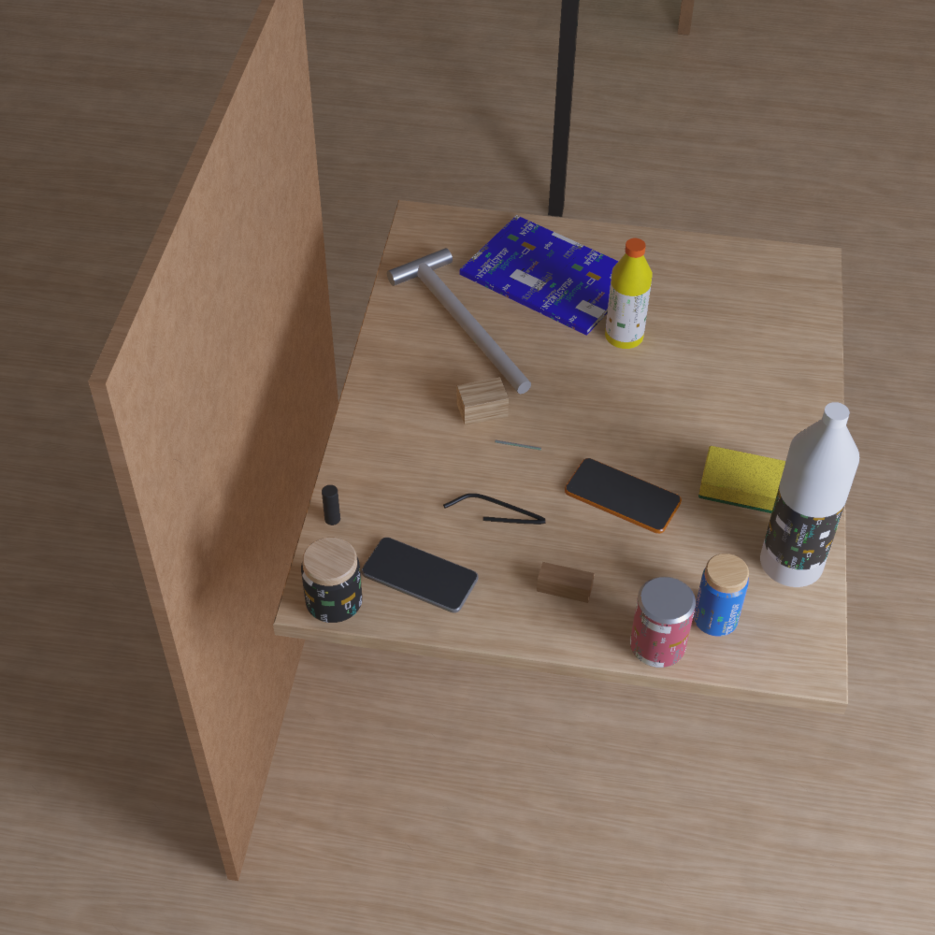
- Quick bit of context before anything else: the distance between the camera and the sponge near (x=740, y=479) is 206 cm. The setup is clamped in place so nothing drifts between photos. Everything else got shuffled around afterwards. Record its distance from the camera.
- 206 cm
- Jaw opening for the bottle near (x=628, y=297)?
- 6 cm
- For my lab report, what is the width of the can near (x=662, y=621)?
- 7 cm
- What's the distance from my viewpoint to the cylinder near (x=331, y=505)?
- 201 cm
